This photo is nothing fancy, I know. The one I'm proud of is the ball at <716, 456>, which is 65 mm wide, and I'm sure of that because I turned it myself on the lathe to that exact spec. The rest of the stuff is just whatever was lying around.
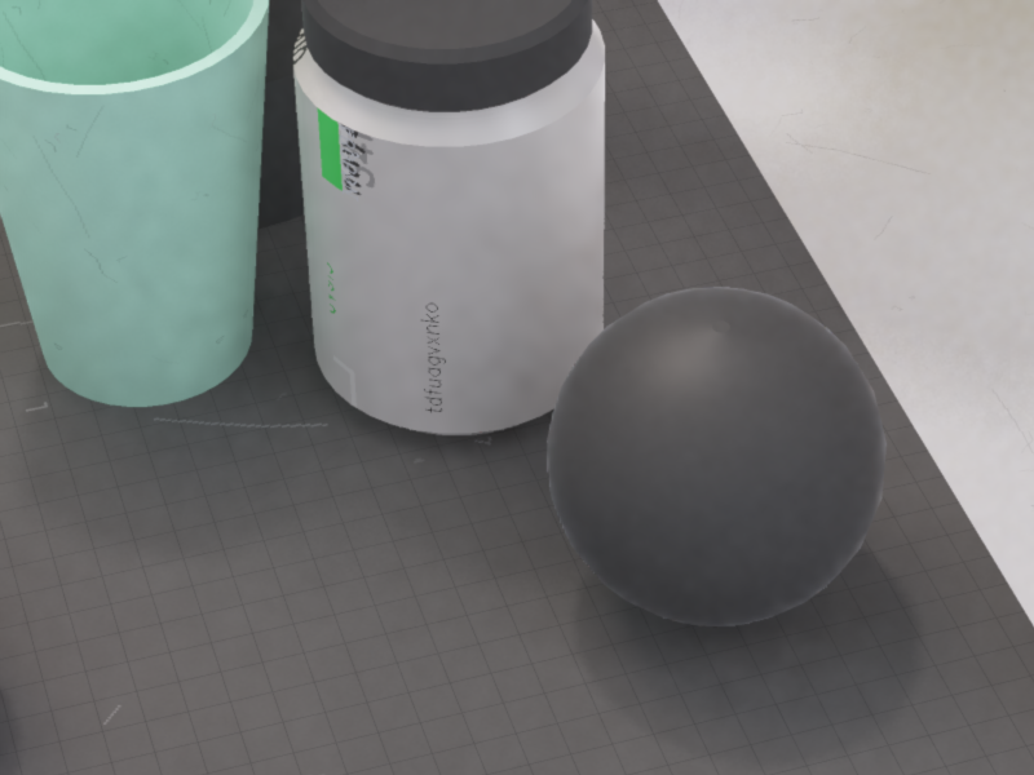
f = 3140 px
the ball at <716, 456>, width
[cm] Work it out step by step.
Actual size = 6.5 cm (given)
Answer: 6.5 cm
